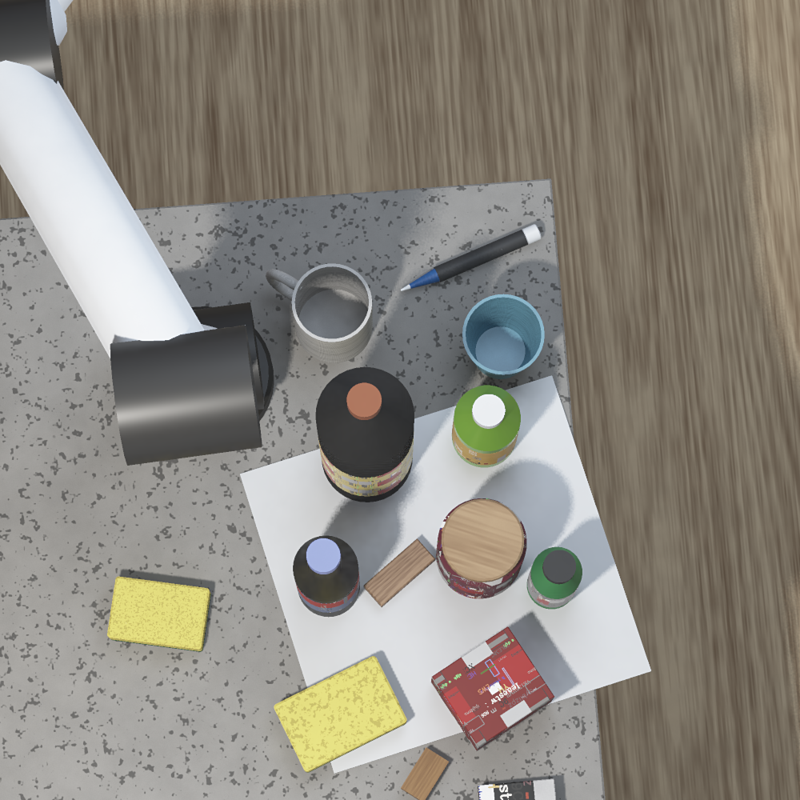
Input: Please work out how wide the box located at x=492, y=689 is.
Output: 9 cm
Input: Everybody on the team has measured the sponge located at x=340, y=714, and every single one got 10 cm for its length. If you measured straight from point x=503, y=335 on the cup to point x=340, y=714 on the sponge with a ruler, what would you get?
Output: 38 cm
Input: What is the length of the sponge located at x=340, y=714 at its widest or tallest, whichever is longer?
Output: 10 cm
